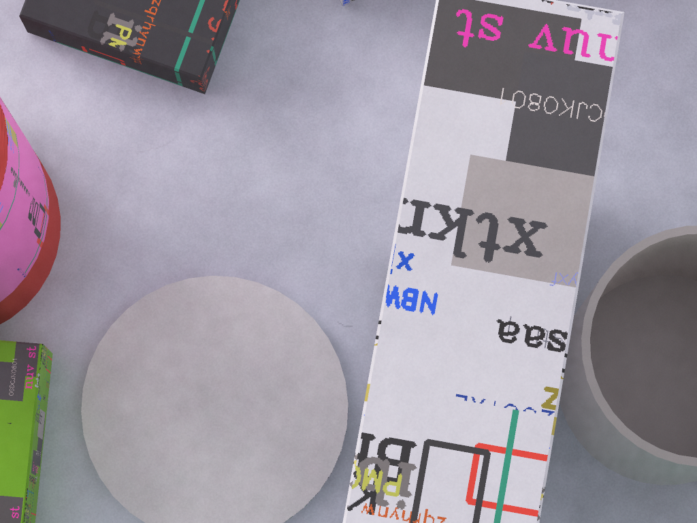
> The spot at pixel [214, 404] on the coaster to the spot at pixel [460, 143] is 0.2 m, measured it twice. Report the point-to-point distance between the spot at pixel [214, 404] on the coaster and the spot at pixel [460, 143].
0.2 m.
